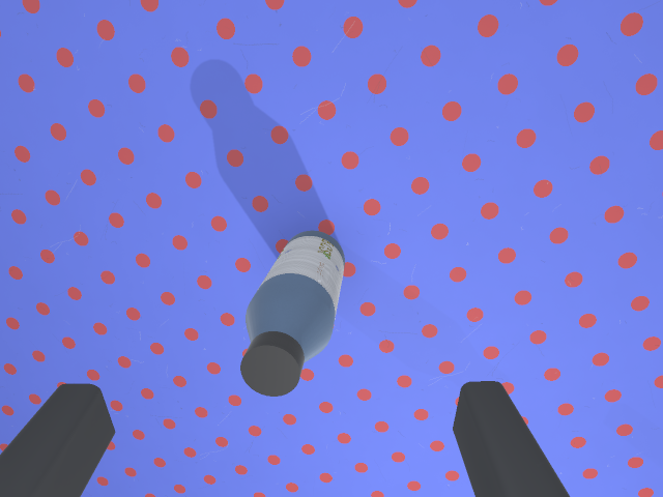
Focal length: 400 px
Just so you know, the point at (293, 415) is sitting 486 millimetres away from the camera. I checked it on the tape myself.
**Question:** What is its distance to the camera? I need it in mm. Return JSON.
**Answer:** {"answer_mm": 486}

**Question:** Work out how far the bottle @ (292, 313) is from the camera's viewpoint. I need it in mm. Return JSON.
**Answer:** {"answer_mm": 267}

